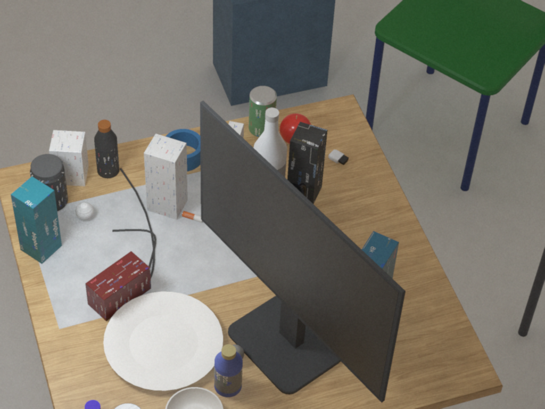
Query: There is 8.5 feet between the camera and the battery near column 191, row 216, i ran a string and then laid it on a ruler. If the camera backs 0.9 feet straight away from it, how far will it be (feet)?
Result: 9.4 feet
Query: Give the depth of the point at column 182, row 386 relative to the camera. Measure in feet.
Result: about 7.7 feet
